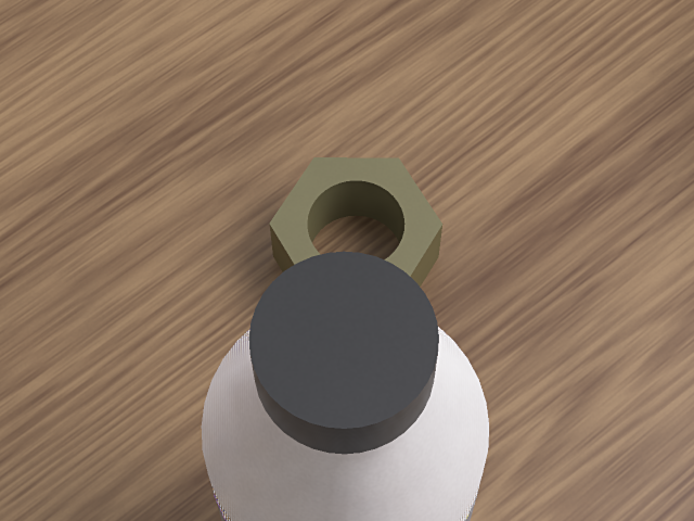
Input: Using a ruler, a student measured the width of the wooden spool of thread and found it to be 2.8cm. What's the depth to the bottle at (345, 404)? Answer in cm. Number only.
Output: 22.9
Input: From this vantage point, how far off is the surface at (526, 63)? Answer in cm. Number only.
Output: 42.3
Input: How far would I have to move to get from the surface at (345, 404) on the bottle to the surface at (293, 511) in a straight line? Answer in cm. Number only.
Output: 3.5
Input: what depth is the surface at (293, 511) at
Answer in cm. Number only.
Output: 25.5
